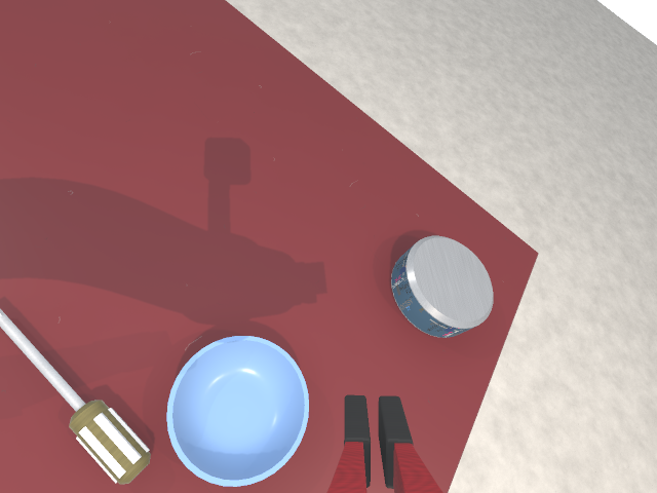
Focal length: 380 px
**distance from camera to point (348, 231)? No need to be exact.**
It's about 35 cm away.

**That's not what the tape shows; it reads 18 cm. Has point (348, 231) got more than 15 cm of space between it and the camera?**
Yes.

